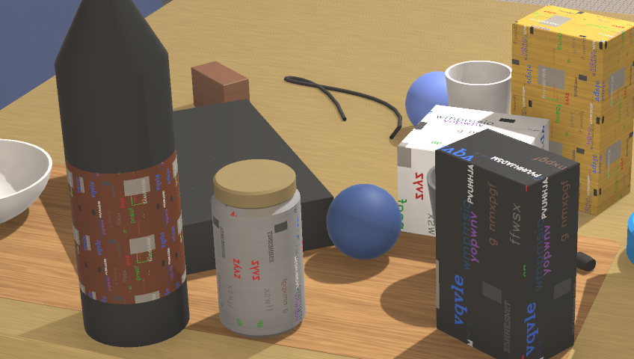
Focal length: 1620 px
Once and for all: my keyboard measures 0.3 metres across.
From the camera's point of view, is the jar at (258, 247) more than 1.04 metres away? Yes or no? yes
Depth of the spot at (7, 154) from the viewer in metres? 1.59
